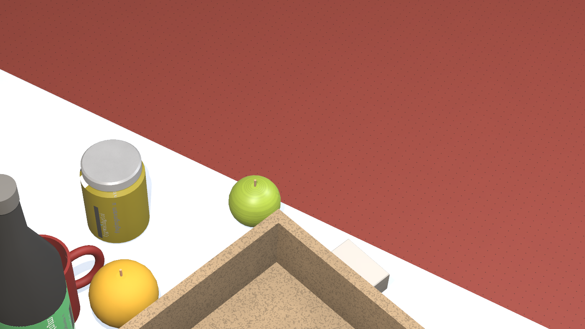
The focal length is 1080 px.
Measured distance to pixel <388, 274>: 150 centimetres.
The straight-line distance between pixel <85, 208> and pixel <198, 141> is 119.1 centimetres.
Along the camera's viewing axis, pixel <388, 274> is 150 centimetres out.
